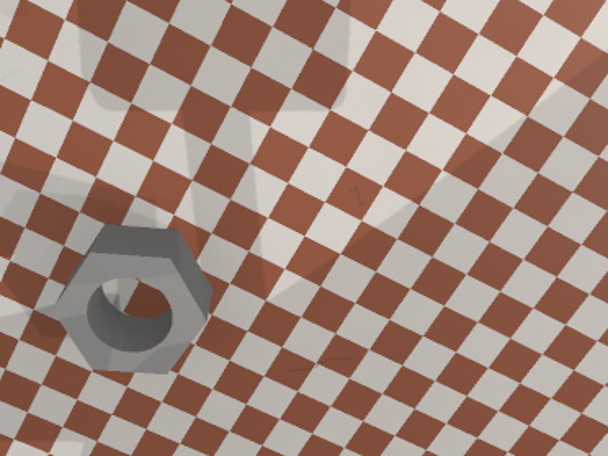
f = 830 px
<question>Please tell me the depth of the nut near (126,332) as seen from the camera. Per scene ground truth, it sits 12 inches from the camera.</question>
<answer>12 inches.</answer>
